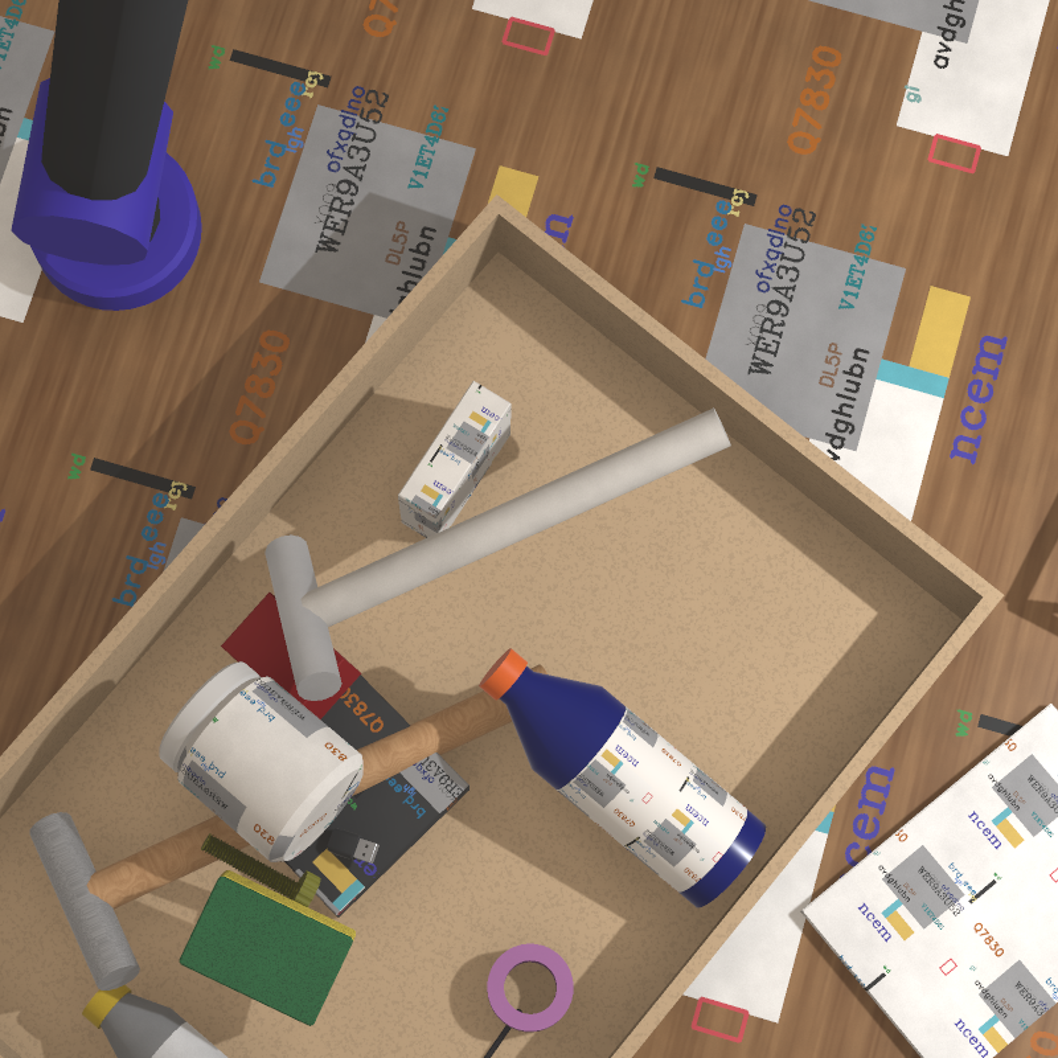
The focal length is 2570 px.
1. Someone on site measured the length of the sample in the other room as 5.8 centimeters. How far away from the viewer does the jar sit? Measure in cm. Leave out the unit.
148
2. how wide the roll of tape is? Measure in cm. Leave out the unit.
5
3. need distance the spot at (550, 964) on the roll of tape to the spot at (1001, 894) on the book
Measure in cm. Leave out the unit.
28
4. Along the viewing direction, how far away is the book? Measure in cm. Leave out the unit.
158
